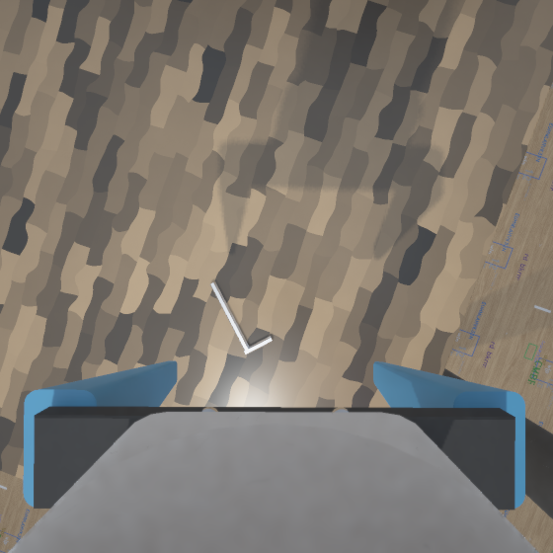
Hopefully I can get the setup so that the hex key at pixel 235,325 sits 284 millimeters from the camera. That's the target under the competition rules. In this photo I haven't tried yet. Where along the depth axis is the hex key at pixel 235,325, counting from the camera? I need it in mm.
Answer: Its depth is about 228 millimeters.
